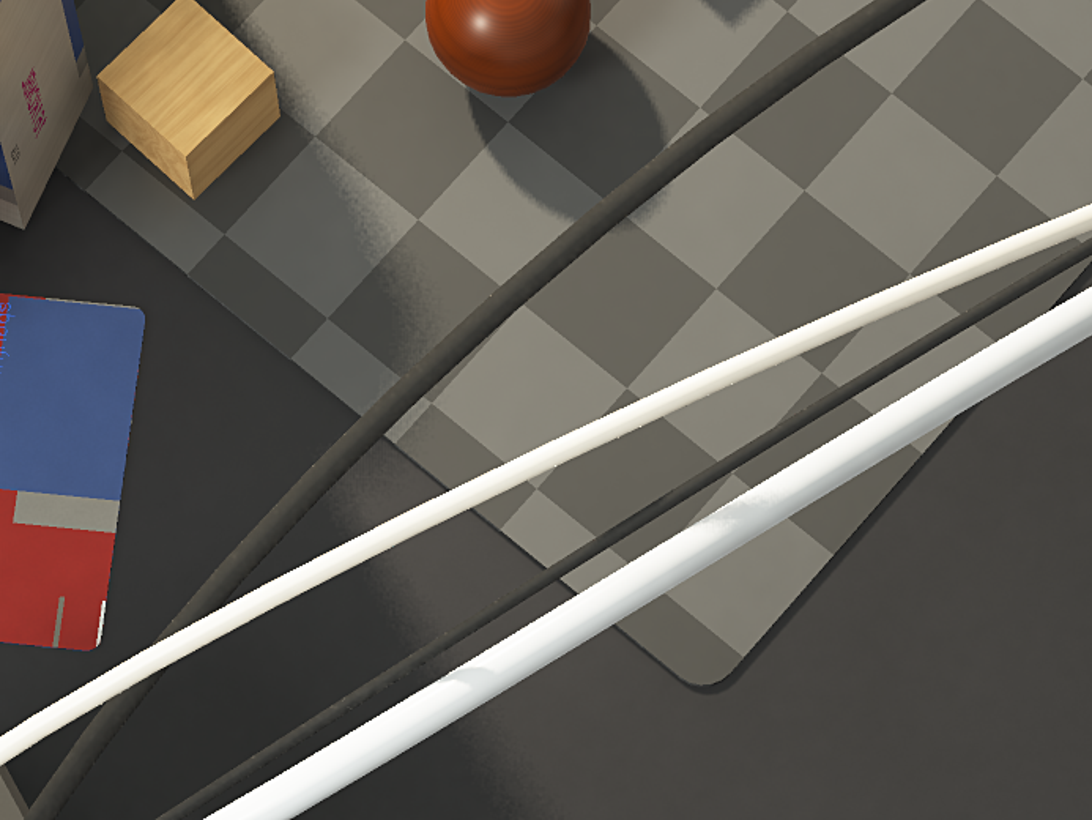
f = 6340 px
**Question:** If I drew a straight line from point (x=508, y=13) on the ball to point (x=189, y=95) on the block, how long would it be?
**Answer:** 0.08 m

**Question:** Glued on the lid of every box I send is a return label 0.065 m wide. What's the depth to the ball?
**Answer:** 1.5 m

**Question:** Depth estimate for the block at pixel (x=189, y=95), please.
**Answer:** 1.5 m

